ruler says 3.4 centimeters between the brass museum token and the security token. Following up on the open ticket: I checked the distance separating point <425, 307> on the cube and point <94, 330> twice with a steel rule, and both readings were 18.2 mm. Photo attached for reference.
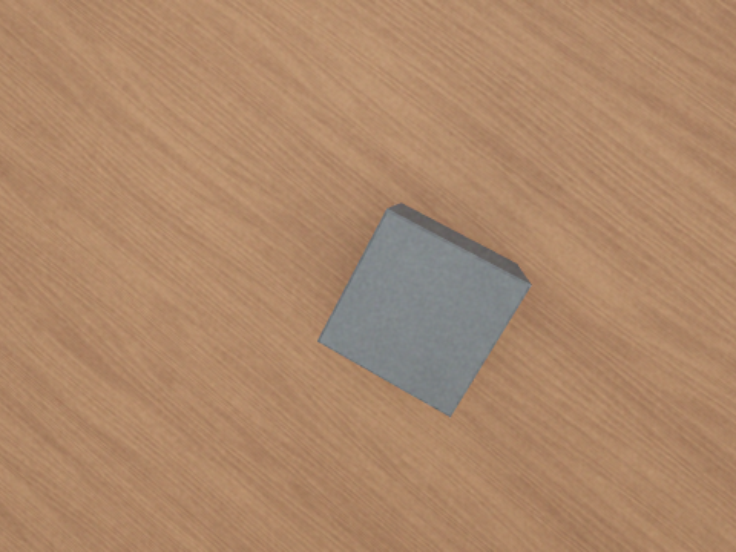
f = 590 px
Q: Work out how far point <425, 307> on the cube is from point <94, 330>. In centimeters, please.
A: That 18.2 mm doesn't fit this picture. I'd estimate 18.2 centimeters.
